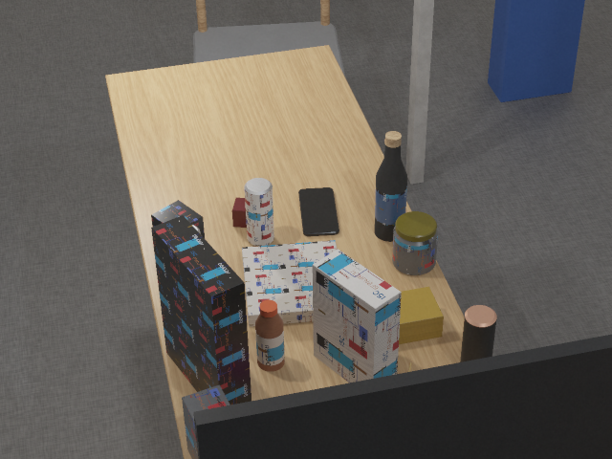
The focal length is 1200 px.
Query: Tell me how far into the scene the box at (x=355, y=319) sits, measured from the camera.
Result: approx. 6.4 feet
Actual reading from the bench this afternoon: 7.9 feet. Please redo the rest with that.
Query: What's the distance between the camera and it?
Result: 7.9 feet
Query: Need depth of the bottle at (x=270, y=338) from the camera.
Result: approx. 8.2 feet
